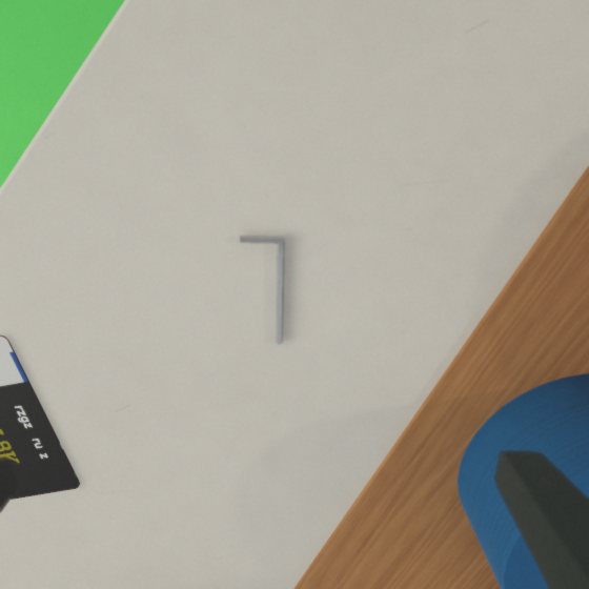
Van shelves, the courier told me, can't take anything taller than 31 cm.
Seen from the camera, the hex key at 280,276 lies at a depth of 17 cm.
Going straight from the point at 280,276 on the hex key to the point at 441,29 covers 10 cm.
